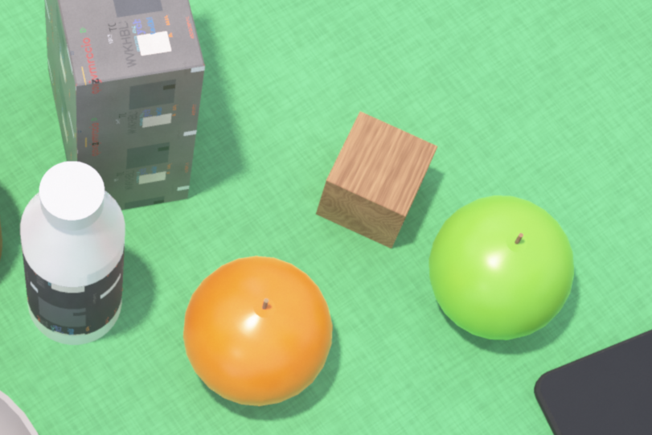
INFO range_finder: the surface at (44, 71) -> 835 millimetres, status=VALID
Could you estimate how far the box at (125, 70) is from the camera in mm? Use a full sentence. In camera coordinates, the box at (125, 70) has a depth of 685 millimetres.
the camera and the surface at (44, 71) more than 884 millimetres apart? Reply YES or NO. NO
